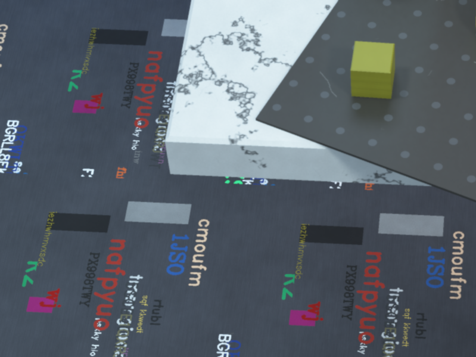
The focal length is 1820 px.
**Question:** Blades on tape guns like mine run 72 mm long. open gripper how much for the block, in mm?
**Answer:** 21 mm.

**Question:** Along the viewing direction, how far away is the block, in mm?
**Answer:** 863 mm.

